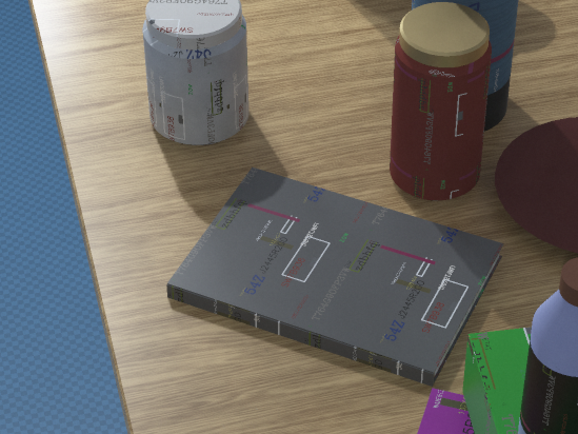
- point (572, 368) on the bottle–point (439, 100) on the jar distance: 36.2 cm
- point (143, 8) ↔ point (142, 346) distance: 43.3 cm
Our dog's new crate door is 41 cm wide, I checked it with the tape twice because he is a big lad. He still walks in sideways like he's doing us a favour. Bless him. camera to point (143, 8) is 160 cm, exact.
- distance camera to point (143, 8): 160 cm
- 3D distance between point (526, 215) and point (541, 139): 9.7 cm
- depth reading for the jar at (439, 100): 132 cm
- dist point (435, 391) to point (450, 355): 7.5 cm
